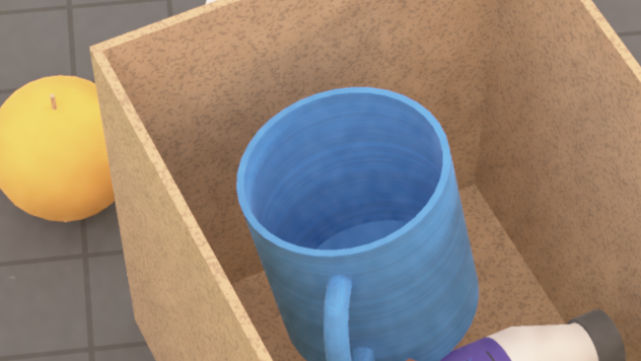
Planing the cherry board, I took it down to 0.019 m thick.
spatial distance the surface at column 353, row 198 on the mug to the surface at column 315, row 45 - 0.071 m
